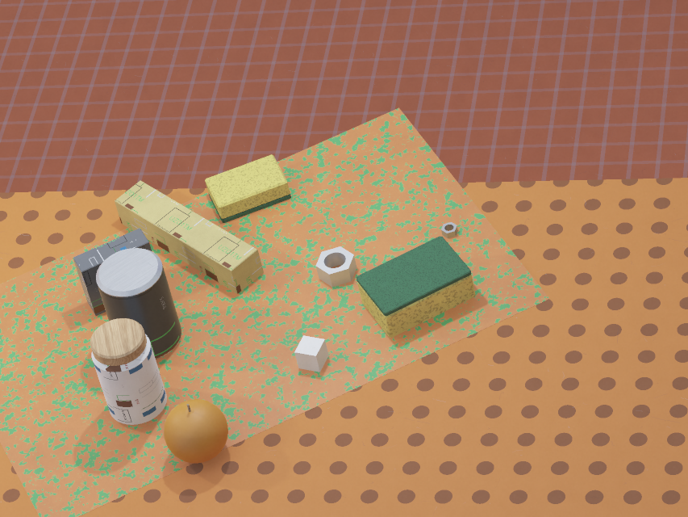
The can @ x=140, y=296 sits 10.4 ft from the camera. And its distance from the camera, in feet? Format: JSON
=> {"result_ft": 10.4}
